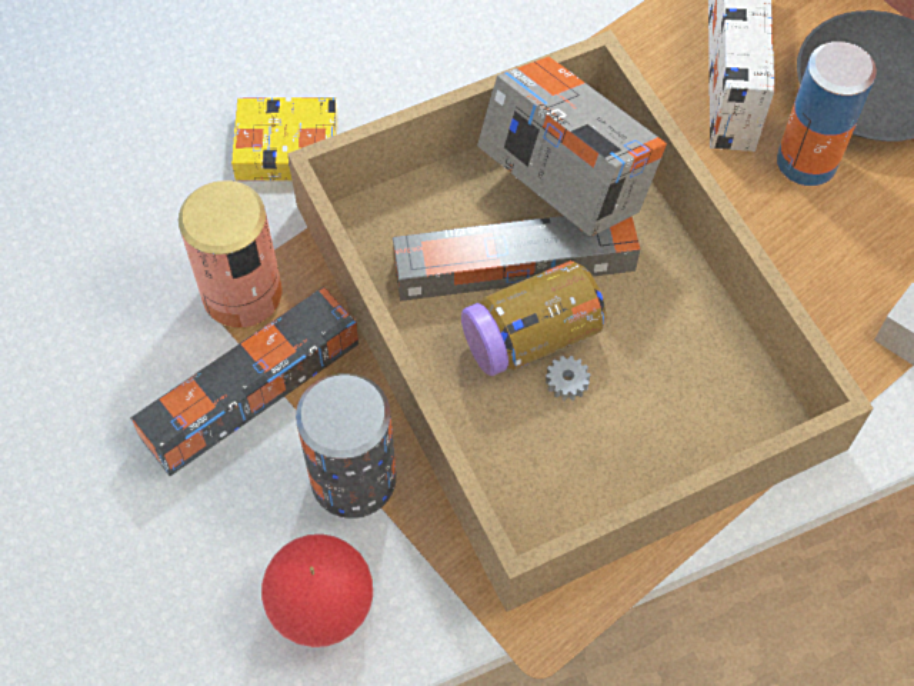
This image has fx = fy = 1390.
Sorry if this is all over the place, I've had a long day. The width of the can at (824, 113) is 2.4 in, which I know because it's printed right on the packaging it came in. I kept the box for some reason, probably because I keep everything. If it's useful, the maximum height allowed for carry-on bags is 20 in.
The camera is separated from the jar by 50 in.
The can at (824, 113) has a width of 2.4 in.
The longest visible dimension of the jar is 5.2 in.
